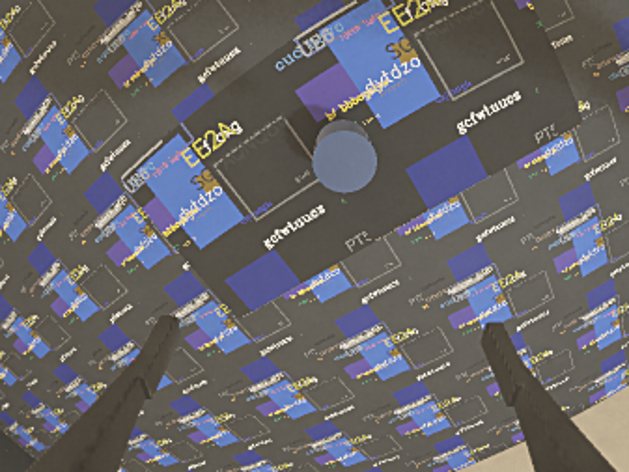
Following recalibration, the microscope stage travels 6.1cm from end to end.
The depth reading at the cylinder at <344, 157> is 34cm.
